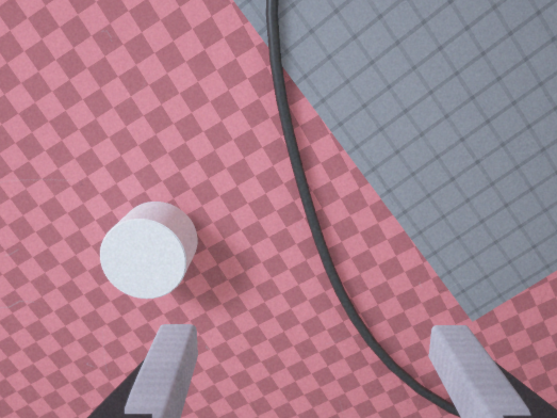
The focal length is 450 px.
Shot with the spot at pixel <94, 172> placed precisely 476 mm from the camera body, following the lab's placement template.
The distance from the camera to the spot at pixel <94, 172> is 476 mm.
